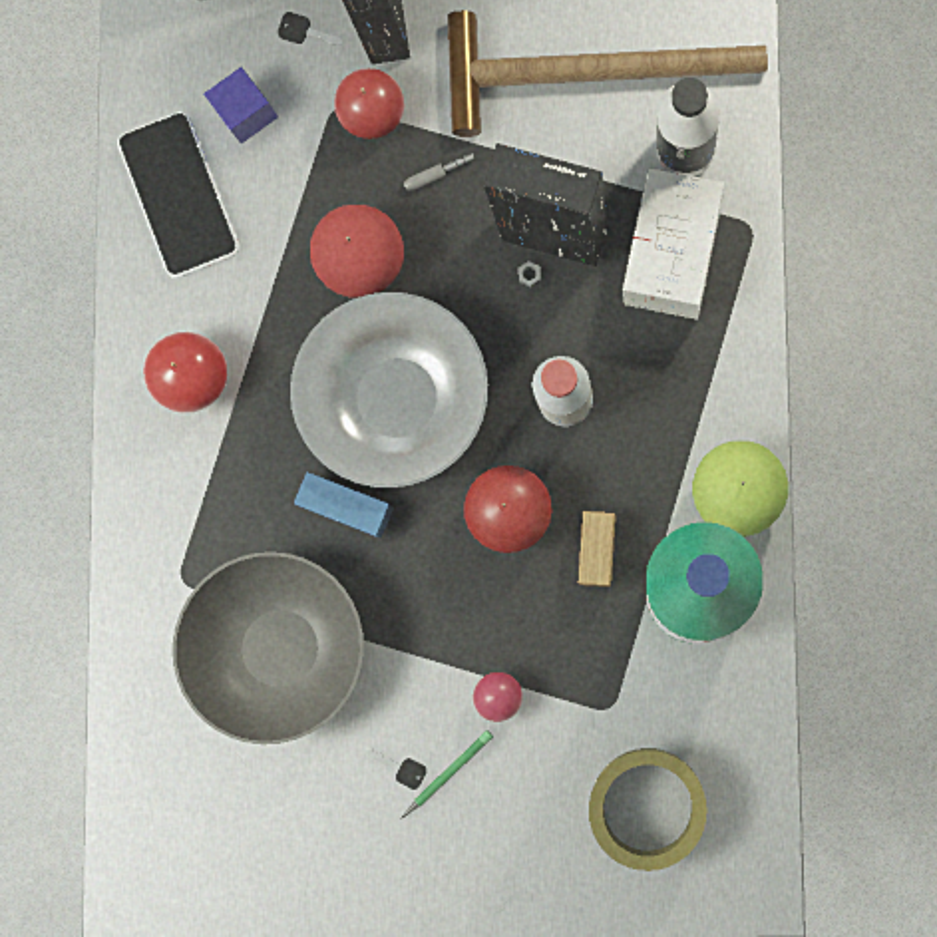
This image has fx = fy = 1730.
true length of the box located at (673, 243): 0.4 feet
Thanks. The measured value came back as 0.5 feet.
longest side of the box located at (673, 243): 0.5 feet
